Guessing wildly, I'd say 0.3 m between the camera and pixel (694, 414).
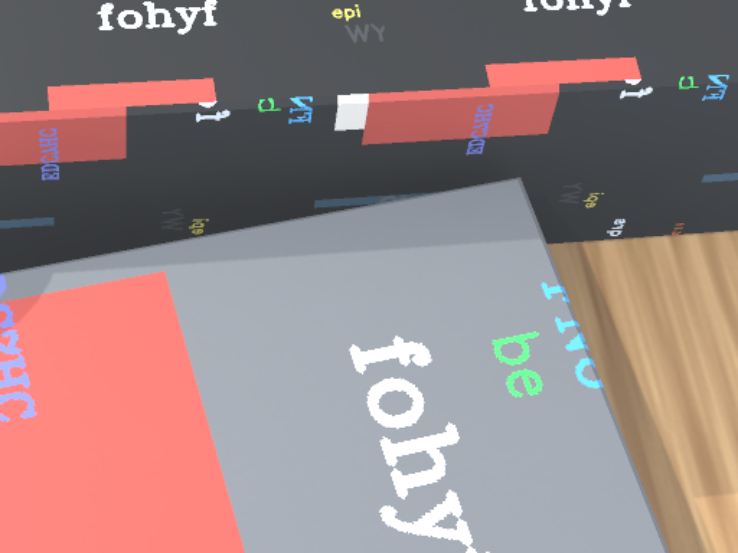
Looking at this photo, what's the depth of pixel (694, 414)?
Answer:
0.281 m
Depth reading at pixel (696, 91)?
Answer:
0.265 m
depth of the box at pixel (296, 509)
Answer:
0.24 m
